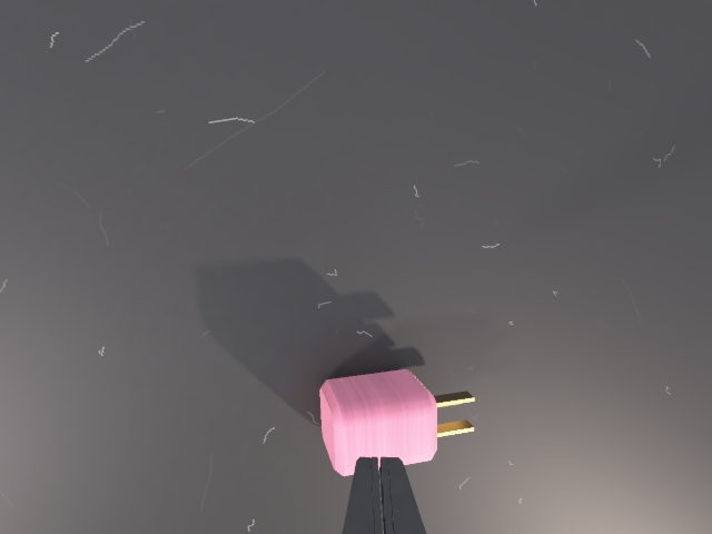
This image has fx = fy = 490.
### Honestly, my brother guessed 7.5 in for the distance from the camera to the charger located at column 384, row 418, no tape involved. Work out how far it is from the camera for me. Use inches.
6.8 in

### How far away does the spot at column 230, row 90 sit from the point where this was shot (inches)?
6.8 in

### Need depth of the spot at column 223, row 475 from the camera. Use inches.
7.8 in

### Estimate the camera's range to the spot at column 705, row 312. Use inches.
9.6 in

